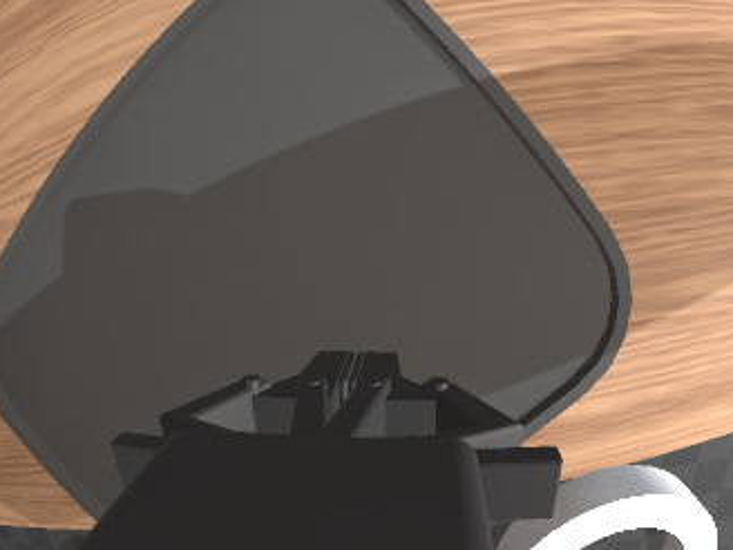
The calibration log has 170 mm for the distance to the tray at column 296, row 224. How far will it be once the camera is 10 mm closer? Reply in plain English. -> That would be 160 mm.
